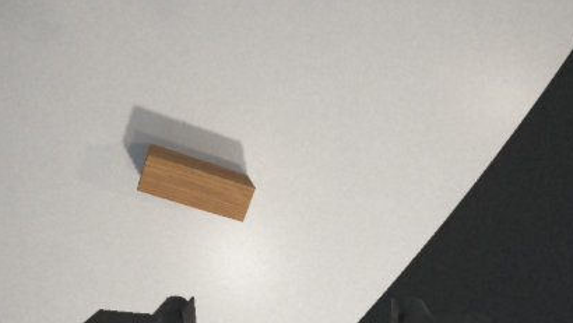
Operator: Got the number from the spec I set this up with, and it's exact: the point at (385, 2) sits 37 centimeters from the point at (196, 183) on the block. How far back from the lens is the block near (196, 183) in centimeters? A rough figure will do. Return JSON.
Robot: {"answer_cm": 54}
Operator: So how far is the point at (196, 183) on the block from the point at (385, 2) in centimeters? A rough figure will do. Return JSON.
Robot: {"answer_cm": 37}
